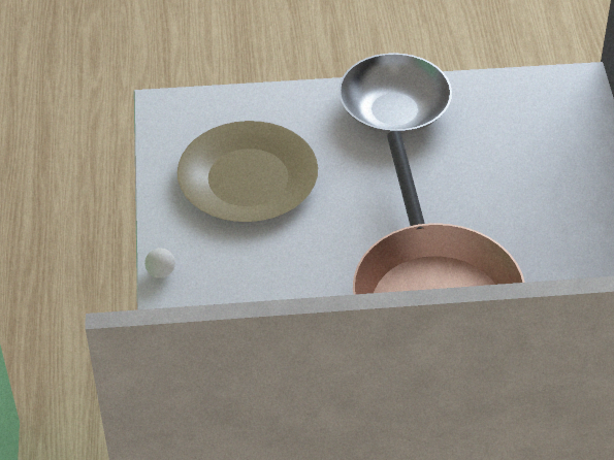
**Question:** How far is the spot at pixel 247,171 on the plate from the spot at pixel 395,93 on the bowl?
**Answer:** Roughly 0.9 ft

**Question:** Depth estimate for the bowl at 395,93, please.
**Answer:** Roughly 8.4 ft

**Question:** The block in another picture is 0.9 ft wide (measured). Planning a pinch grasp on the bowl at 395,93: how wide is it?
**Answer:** Roughly 0.6 ft

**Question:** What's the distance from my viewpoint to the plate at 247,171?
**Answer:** Roughly 8 ft

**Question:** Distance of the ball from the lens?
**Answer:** Roughly 7.4 ft

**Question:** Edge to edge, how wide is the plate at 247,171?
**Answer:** Roughly 0.7 ft

